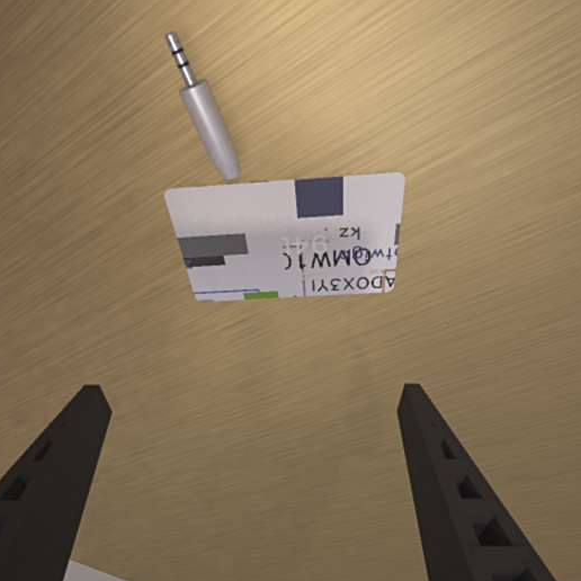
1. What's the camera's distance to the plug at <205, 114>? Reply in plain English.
About 123 mm from the camera.
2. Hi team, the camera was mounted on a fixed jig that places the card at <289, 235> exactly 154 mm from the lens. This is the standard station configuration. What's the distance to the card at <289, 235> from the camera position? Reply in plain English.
154 mm from the camera.
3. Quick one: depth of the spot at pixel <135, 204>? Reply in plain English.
That's 147 mm.
